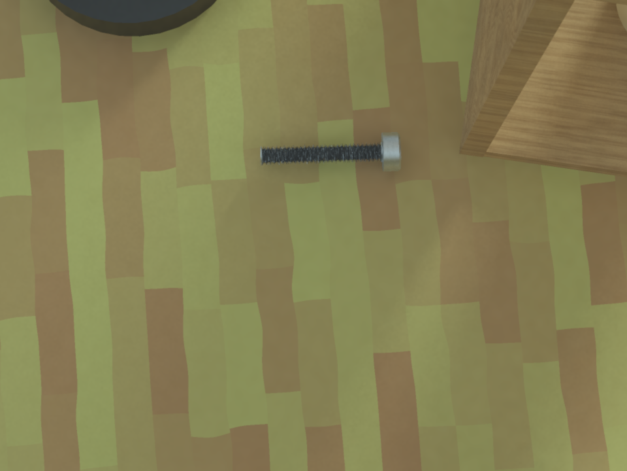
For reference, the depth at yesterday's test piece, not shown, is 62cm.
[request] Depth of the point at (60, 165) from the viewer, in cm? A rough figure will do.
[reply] 78
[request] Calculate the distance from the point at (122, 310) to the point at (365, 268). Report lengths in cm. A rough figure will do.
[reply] 12
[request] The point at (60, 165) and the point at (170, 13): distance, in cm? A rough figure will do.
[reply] 9
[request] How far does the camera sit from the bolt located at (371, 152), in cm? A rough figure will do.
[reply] 77
